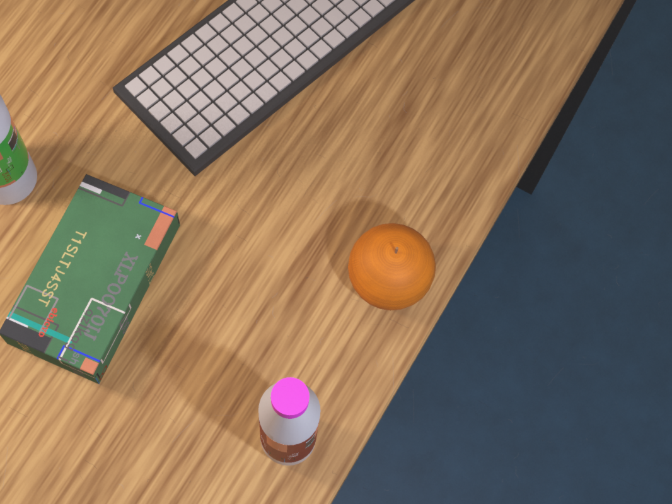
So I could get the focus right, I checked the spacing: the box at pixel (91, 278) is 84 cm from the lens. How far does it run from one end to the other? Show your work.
Depth = 84.0 cm (as stated)
Opposite edges: (47, 361), (133, 193)
Span in the image = √((133 - 47)² + (361 - 193)²) = 189 px
Focal length ≈ 1070 px
Actual span = depth × span in the image / focal length = 84.0 × 189 / 1070 = 14.8 cm
